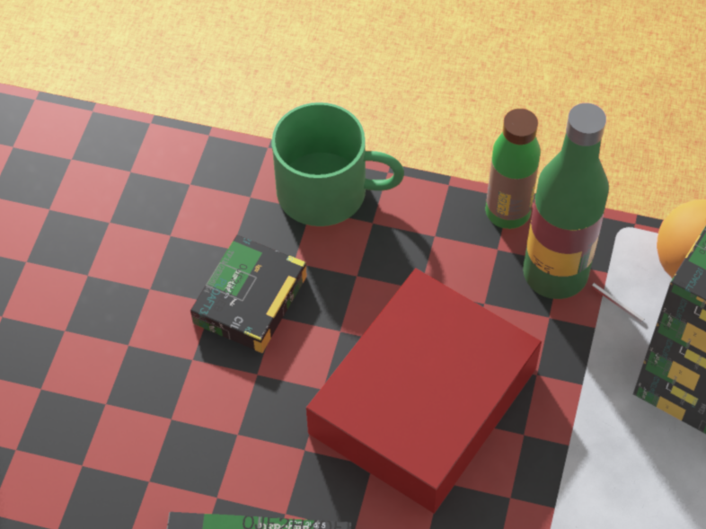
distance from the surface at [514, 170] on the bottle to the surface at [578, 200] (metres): 0.1
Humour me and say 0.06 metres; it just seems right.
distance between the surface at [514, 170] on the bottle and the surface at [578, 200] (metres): 0.1
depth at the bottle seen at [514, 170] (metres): 1.31
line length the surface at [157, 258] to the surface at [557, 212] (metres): 0.38
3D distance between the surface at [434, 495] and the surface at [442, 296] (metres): 0.18
